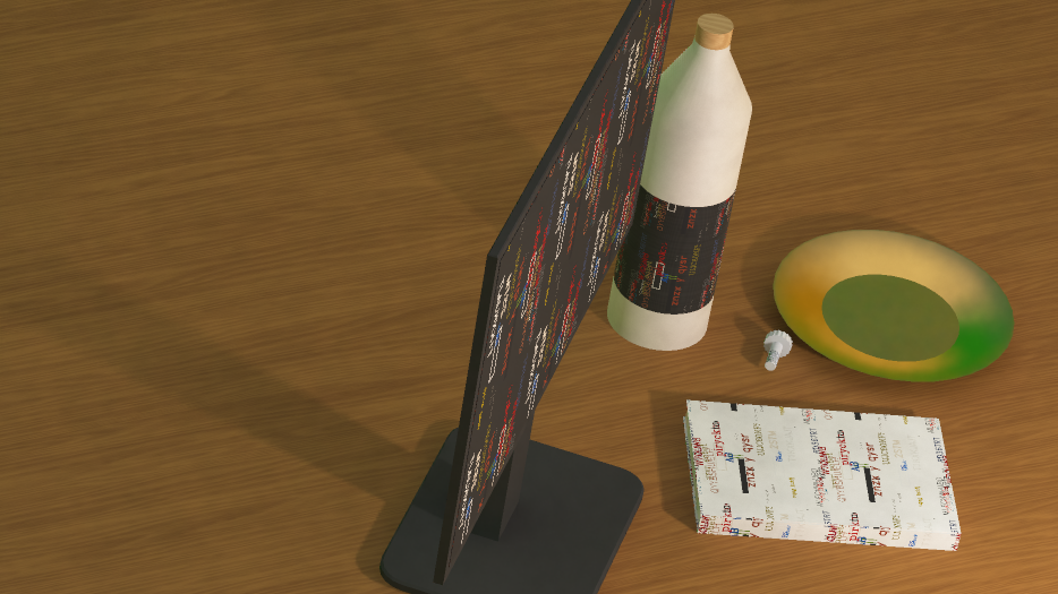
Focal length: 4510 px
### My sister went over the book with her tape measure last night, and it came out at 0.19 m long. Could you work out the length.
0.19 m

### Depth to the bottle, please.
3.22 m

